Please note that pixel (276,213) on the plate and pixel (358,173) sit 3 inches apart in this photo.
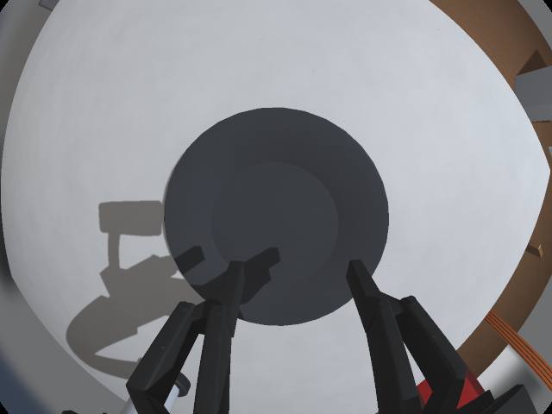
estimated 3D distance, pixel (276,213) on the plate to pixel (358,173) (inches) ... 3
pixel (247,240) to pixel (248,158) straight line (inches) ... 3
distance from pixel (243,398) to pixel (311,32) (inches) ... 20
